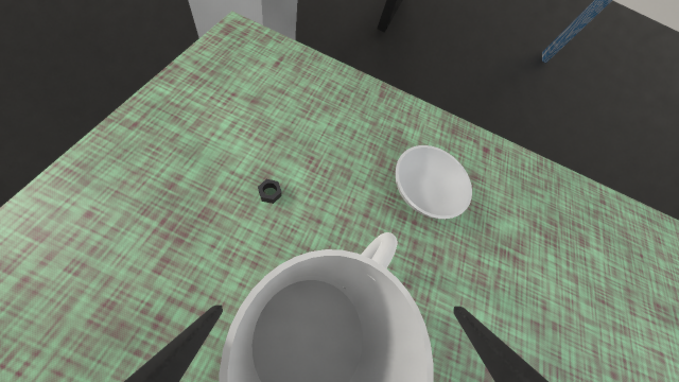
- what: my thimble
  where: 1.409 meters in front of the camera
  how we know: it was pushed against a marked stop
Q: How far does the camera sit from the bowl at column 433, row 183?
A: 0.29 meters
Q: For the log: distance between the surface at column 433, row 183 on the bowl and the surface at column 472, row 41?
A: 2.263 meters
